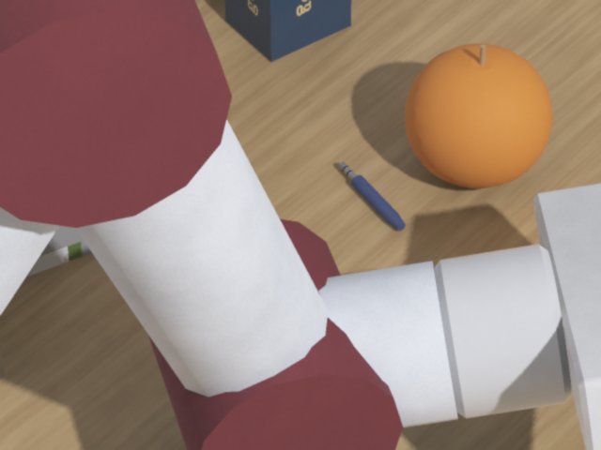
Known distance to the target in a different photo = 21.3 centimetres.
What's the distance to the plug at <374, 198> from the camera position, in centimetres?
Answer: 105.5 centimetres
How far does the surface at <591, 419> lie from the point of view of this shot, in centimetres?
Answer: 82.4 centimetres
